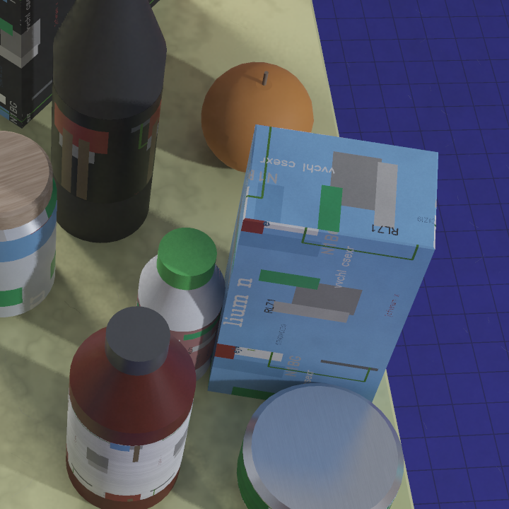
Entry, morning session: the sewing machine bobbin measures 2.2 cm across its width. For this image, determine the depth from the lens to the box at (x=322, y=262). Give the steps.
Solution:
Physical size ~ 9.3 cm
Edges: (229, 256), (419, 287)
Size in pixels = sqrt((419 - 229)**2 + (287 - 256)**2) = 193 px
Focal length ~ 1440 px
Distance = focal length * physical size / size in pixels = 1440 * 9.3 / 193 = 69.4 cm
